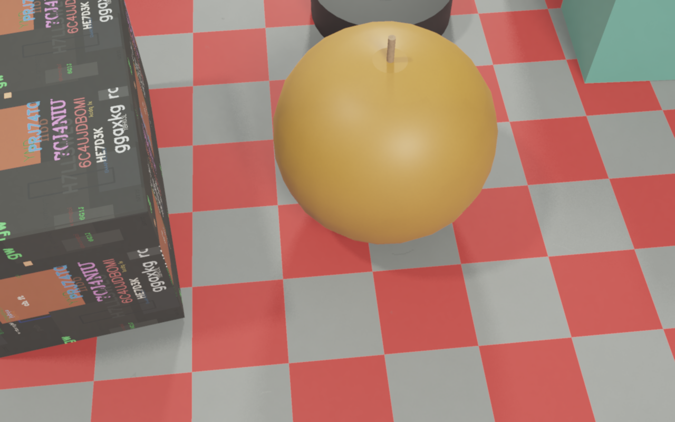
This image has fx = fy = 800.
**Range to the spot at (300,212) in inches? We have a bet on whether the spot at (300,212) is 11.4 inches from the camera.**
12.7 inches

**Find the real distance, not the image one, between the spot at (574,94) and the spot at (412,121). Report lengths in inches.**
5.2 inches

